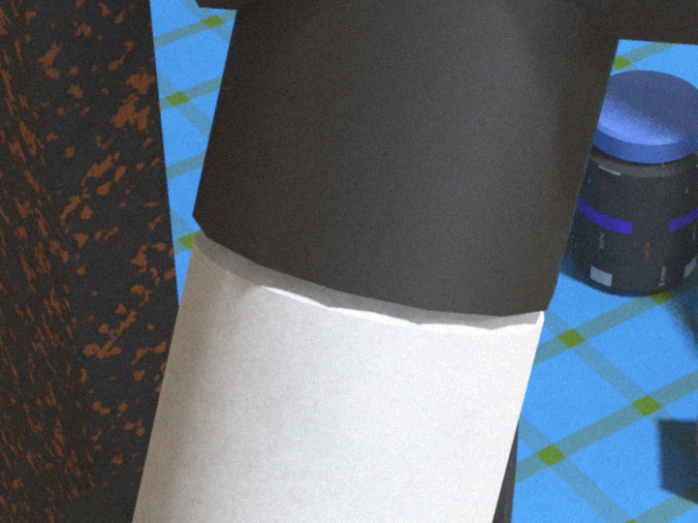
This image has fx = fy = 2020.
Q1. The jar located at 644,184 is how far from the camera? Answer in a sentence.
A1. Measured from the camera, the jar located at 644,184 is 1000 mm away.

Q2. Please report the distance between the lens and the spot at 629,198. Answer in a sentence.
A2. The distance from the camera to the spot at 629,198 is 1007 mm.

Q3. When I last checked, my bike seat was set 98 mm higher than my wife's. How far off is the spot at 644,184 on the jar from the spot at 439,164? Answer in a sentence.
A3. The direct distance between the spot at 644,184 on the jar and the spot at 439,164 works out to 749 mm.

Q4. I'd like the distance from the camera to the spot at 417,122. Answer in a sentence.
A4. In camera coordinates, the spot at 417,122 has a depth of 262 mm.

